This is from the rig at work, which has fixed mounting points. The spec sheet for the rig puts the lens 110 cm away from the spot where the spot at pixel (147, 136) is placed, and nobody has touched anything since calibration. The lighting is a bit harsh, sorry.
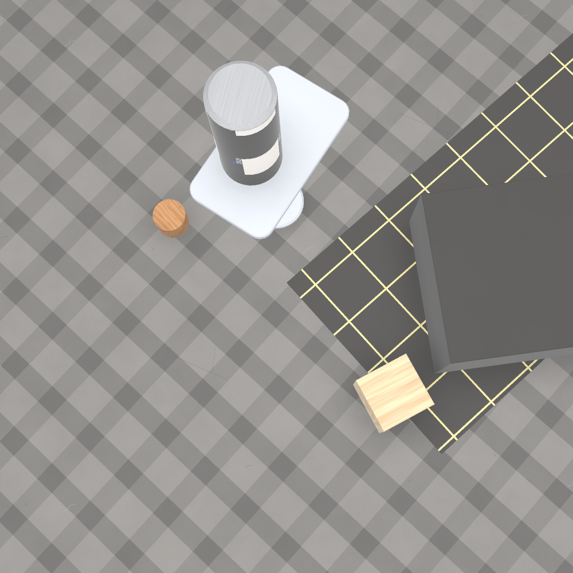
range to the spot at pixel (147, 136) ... 110 cm
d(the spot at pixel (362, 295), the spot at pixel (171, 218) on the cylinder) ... 25 cm
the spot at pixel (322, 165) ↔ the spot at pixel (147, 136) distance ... 23 cm
